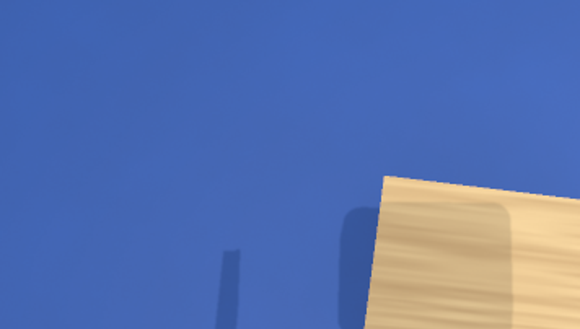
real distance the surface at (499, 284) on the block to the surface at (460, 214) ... 1 in
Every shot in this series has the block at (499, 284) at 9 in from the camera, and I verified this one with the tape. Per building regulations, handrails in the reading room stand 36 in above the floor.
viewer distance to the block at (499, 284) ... 9 in
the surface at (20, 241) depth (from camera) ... 11 in
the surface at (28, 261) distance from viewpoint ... 11 in
